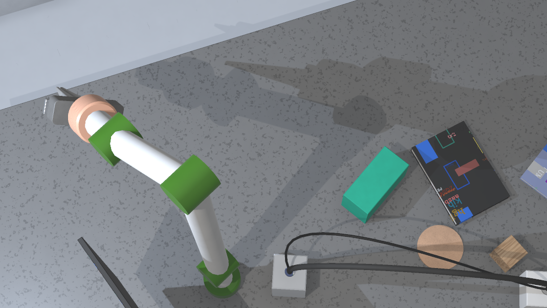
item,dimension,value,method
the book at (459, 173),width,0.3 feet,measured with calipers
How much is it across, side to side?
0.3 feet.
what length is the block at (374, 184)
0.3 feet.
